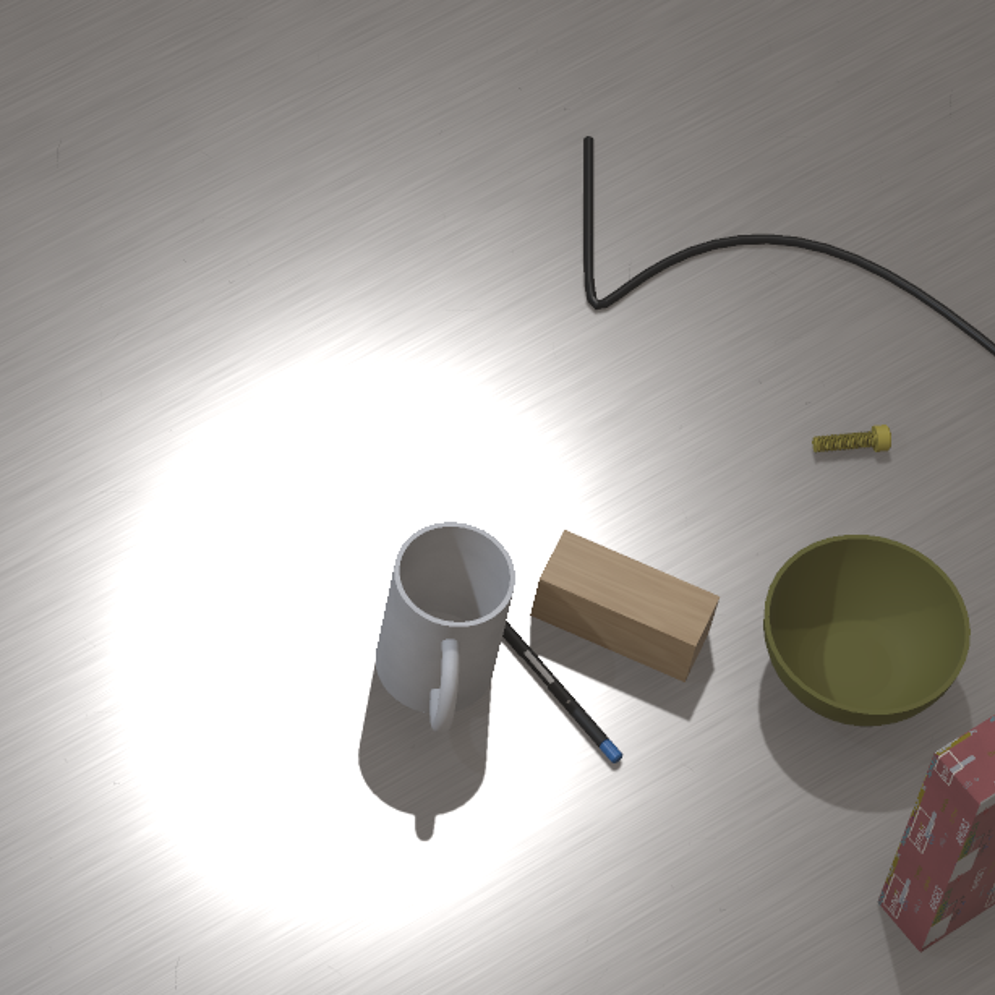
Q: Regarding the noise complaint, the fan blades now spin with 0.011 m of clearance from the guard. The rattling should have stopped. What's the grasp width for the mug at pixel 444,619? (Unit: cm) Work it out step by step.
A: Depth ≈ 333.4 cm
Edges: (384, 611), (500, 640)
Apparent size = √((500 − 384)² + (640 − 611)²) = 120 px
Focal length ≈ 6000 px
Physical size = depth × apparent size / focal length = 333.4 × 120 / 6000 = 6.7 cm
